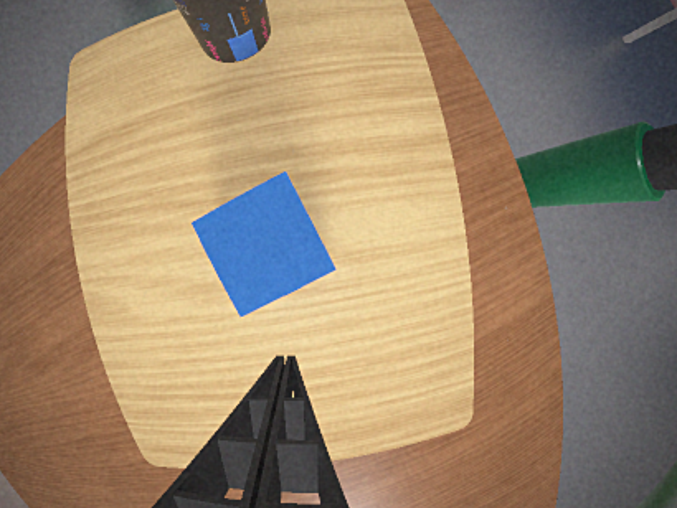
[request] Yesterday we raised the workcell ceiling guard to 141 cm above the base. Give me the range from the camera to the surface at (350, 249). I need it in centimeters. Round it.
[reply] 20 cm
